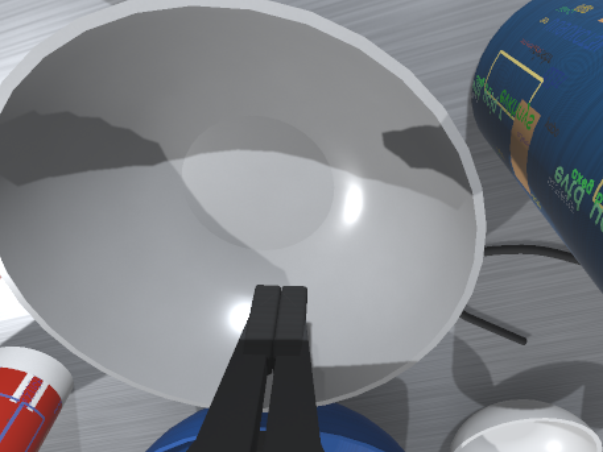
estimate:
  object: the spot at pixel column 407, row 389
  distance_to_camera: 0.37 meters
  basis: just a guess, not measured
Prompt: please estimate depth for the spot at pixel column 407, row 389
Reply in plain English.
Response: 0.278 meters.

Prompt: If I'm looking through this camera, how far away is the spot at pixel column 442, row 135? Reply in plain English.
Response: The camera is 0.128 meters from the spot at pixel column 442, row 135.

